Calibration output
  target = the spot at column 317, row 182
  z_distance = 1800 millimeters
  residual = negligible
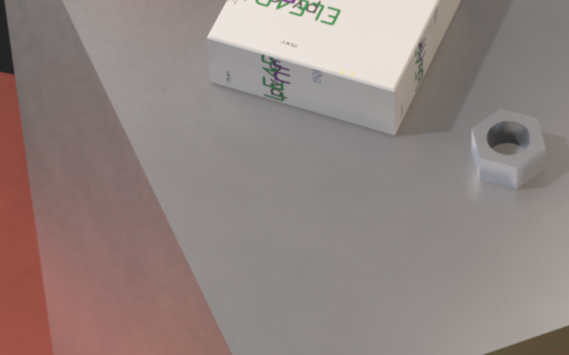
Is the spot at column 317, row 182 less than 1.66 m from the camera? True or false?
false
